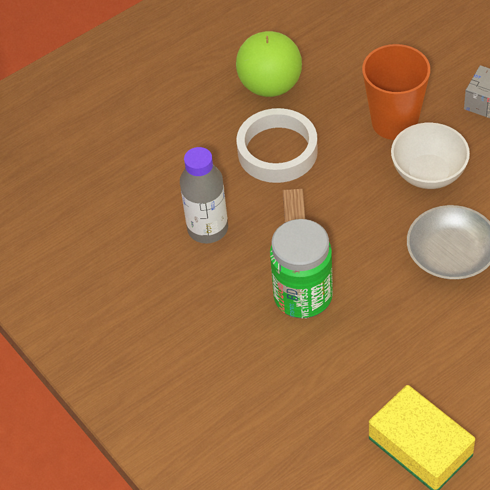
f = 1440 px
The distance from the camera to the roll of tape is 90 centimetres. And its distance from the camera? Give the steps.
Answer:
Depth ≈ 90.0 cm (from the question)
Answer: 90.0 cm
